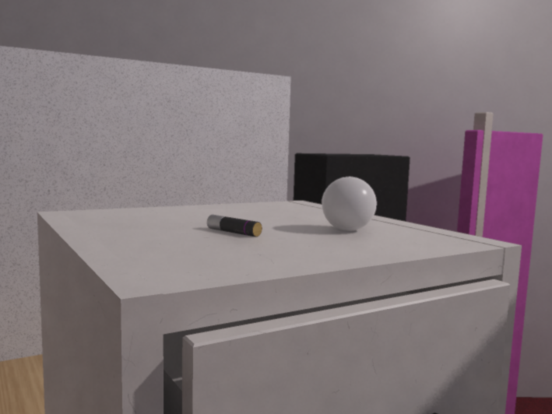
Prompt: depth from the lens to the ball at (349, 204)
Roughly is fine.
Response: Approx. 36 centimetres

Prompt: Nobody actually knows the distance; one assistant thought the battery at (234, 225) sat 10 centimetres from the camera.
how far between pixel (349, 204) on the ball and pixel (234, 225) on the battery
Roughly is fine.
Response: Approx. 8 centimetres

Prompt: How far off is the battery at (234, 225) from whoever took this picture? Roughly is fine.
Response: Approx. 35 centimetres

